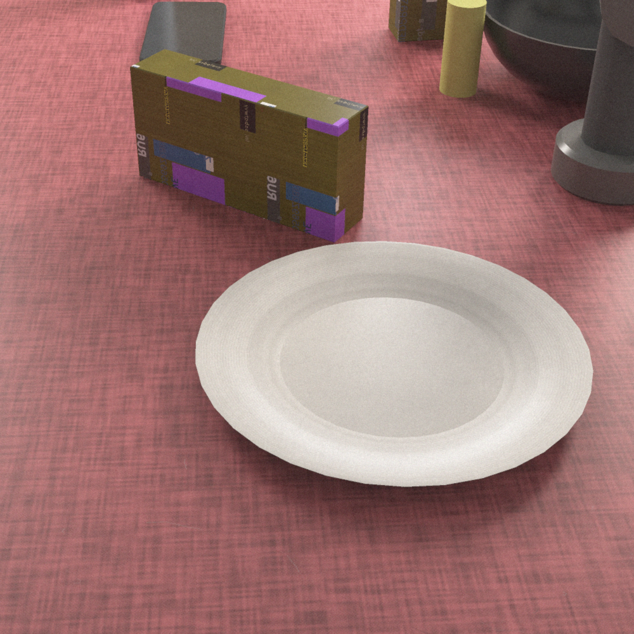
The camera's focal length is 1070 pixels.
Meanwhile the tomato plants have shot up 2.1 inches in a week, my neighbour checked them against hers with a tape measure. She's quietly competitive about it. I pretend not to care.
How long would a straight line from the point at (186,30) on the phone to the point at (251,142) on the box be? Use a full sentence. The segment joining the point at (186,30) on the phone and the point at (251,142) on the box has a length of 14.1 inches.
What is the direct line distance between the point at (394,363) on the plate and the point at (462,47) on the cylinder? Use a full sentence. Measured point to point, the point at (394,363) on the plate and the point at (462,47) on the cylinder are 16 inches apart.
